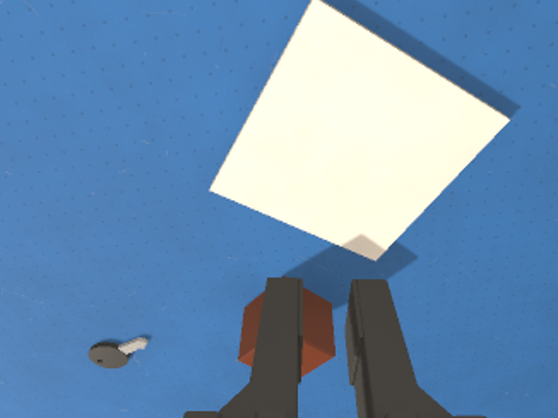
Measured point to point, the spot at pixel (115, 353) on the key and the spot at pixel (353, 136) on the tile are 22.7 centimetres apart.
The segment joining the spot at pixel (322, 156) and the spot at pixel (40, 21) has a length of 12.6 centimetres.
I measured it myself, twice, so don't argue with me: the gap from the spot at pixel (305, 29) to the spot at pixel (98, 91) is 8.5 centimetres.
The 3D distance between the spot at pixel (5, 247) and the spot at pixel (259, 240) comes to 13 centimetres.
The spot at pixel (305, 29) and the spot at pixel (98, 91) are 8.5 centimetres apart.
